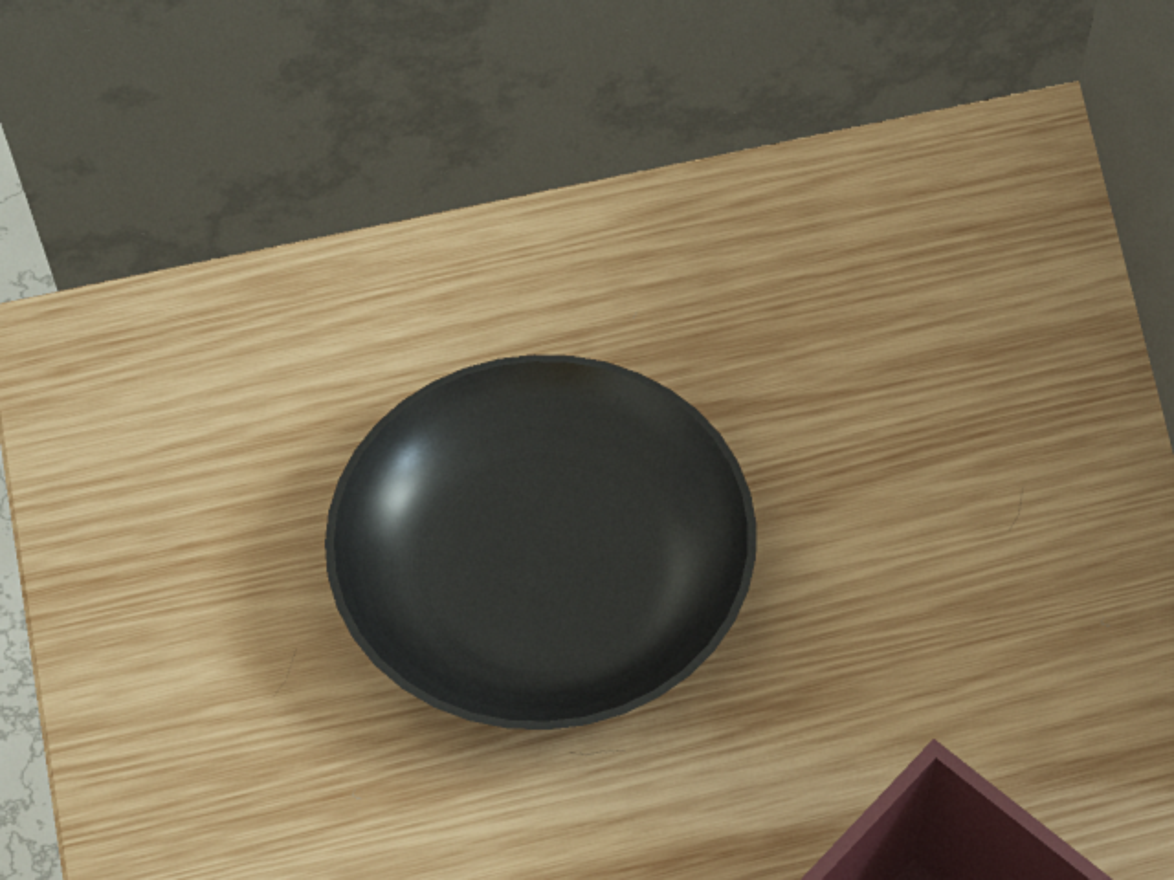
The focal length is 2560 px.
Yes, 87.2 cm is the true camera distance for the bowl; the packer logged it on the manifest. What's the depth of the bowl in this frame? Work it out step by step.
Depth = 87.2 cm (from the question)
Answer: 87.2 cm
